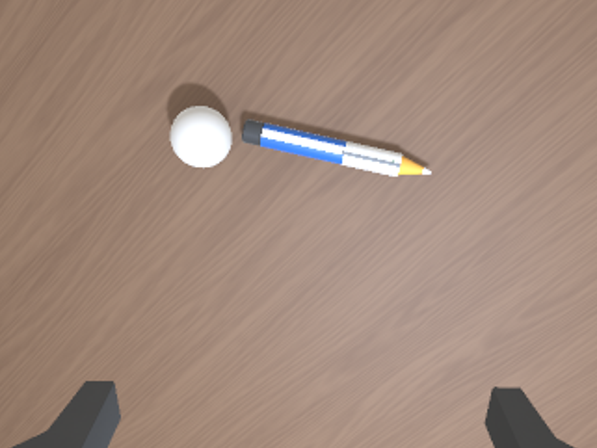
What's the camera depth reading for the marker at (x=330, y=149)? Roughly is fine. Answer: I'd estimate 35 centimetres.
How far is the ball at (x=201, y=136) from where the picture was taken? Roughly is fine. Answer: Somewhere near 34 centimetres.
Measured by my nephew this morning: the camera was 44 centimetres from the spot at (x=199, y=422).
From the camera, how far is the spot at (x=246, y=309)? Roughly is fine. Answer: The depth is 40 centimetres.
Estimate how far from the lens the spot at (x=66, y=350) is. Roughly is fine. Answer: Depth: 43 centimetres.
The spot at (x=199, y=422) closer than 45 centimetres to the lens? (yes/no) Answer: Yes
